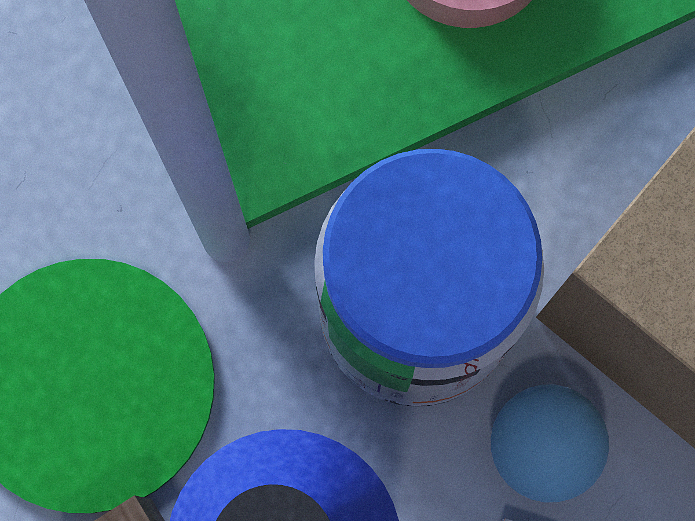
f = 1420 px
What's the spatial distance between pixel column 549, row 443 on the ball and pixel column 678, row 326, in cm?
7 cm
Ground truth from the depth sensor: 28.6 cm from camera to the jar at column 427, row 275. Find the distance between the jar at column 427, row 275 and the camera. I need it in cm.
28.6 cm
